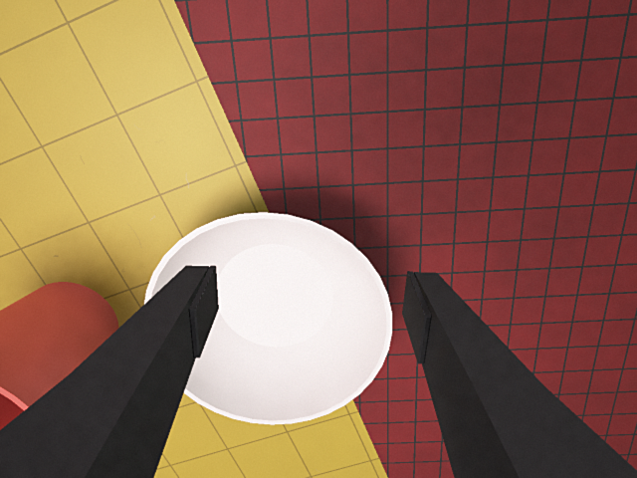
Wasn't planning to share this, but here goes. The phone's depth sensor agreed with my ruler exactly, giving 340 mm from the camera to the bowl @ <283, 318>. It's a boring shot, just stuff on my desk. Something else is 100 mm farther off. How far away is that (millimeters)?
440 mm
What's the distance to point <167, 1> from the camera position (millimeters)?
263 mm
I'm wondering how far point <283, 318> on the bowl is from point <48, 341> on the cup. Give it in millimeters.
153 mm
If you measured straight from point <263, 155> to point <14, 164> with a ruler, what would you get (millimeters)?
168 mm
